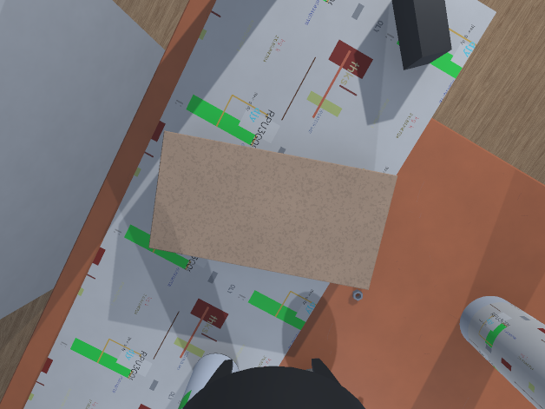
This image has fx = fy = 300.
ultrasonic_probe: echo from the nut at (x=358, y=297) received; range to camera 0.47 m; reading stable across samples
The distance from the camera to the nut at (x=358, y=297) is 0.47 m.
